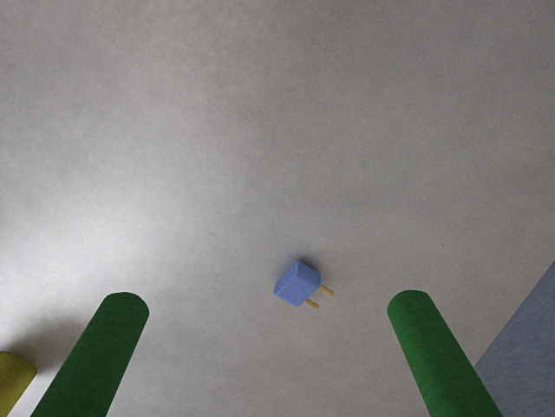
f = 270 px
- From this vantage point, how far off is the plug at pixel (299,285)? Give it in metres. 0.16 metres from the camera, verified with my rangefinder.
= 0.16
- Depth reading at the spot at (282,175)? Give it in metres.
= 0.142
